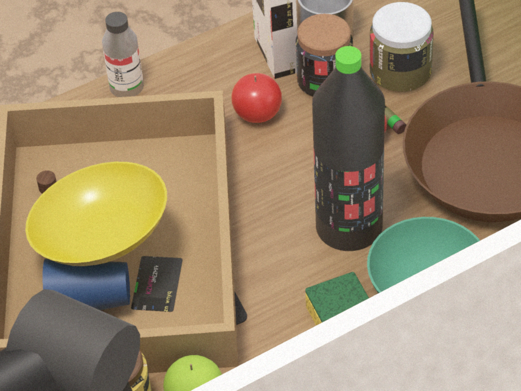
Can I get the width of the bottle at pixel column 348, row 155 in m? roughly 0.09 m
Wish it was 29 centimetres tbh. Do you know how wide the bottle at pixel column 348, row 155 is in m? Roughly 0.09 m.
